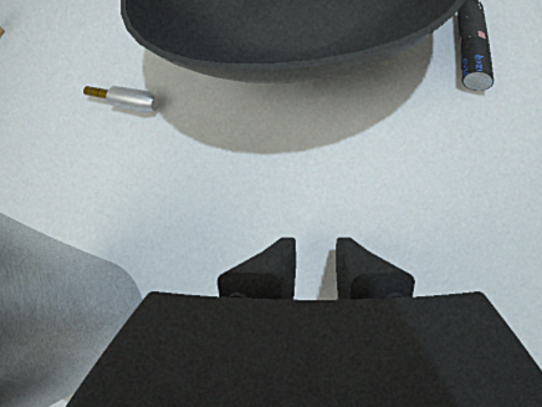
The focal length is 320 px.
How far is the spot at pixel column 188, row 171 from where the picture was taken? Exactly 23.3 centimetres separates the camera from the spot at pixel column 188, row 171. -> 23.3 centimetres
